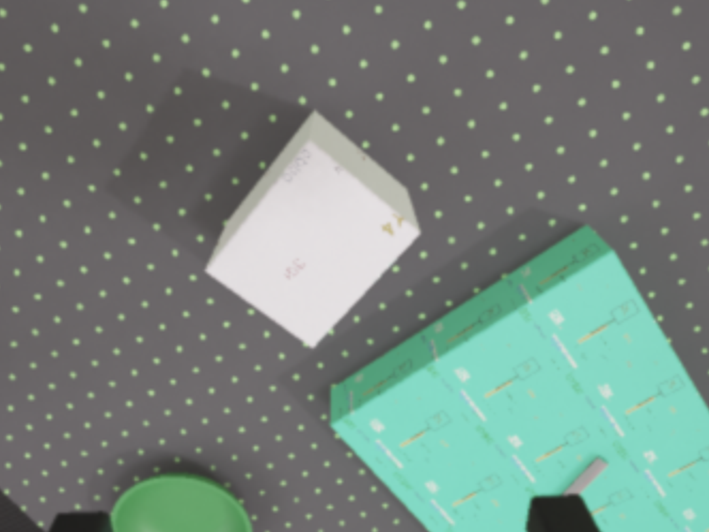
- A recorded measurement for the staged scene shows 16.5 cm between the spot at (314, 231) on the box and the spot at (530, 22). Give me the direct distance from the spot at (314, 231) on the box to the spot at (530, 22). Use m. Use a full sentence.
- The segment joining the spot at (314, 231) on the box and the spot at (530, 22) has a length of 0.165 m.
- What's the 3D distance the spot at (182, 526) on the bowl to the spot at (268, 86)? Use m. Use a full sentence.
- The 3D distance between the spot at (182, 526) on the bowl and the spot at (268, 86) comes to 0.341 m.
